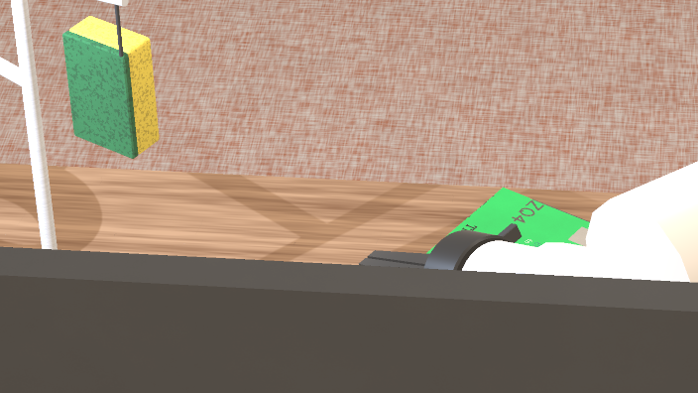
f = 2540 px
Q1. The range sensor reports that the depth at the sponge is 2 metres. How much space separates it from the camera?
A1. In camera coordinates, the sponge has a depth of 2 metres.

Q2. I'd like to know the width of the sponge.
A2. The width of the sponge is 0.07 metres.

